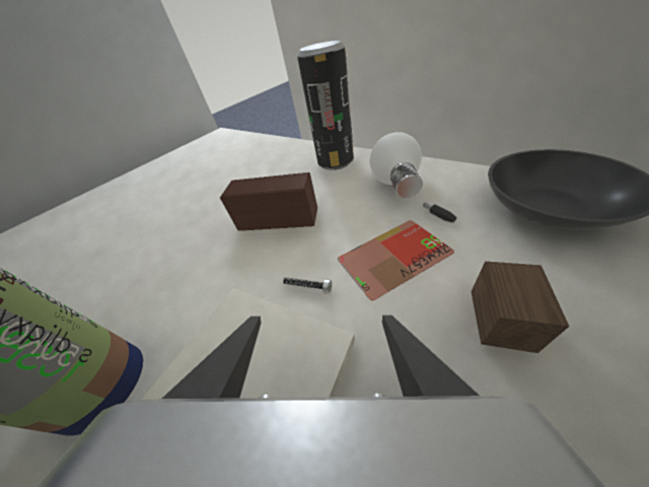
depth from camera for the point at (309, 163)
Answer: 362 mm
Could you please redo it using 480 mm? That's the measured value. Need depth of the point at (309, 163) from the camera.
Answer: 480 mm
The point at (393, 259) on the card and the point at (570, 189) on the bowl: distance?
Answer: 244 mm
